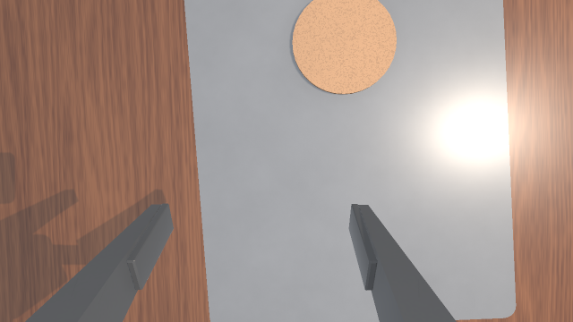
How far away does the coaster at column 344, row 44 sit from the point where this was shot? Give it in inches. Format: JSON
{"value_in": 11.5}
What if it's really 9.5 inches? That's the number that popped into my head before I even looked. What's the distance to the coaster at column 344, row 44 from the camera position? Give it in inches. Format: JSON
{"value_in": 11.5}
